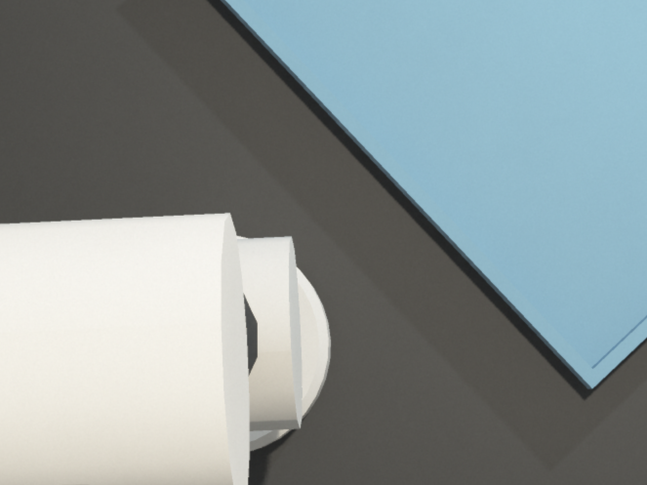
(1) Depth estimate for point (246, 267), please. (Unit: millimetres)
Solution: 757 mm
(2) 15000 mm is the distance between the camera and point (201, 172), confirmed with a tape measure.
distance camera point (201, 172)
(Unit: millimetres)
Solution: 15000 mm can't be right. It looks like about 926 mm.
